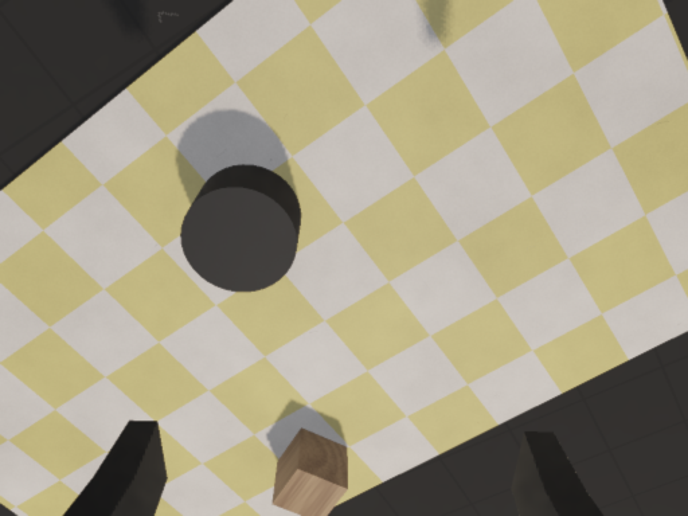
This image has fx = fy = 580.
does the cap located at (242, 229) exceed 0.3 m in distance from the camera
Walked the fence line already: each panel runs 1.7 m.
no
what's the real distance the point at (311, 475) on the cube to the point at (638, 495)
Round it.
They're about 0.18 m apart.
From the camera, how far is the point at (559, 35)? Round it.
Depth: 0.21 m.
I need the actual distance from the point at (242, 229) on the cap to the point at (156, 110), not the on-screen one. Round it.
approx 0.06 m
